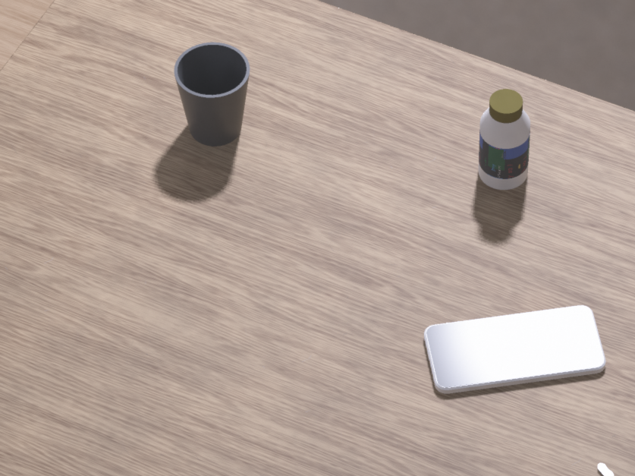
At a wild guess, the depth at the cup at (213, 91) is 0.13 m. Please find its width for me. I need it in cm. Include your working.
Depth ≈ 286.5 cm
Endpoints: (180, 94), (246, 94)
Span in pixels = 246 − 180 = 66 px
Focal length ≈ 3170 px
Real span = depth × span in pixels / focal length = 286.5 × 66 / 3170 = 6.0 cm
